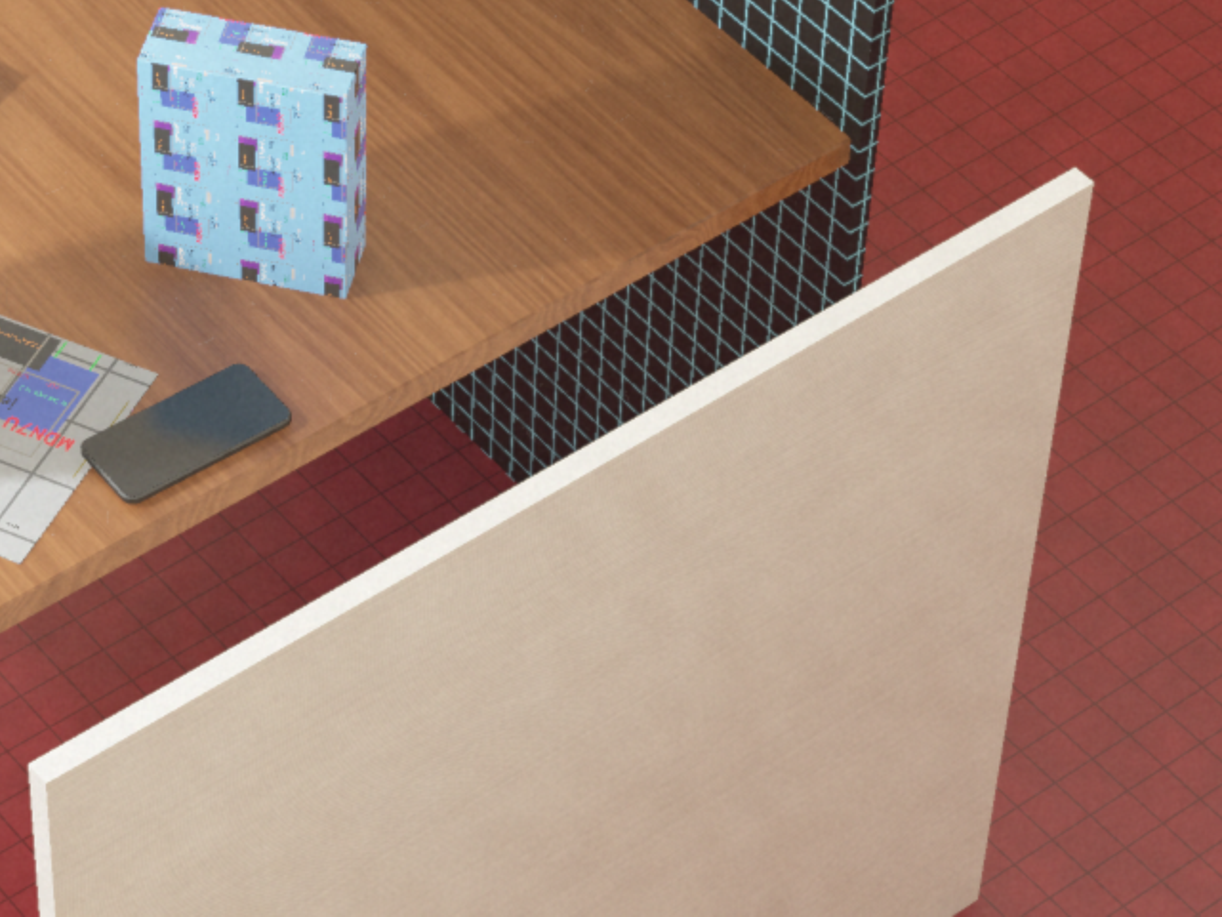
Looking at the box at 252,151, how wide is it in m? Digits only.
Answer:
0.17
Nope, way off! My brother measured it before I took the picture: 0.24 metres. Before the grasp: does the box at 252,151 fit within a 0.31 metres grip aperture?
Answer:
Yep
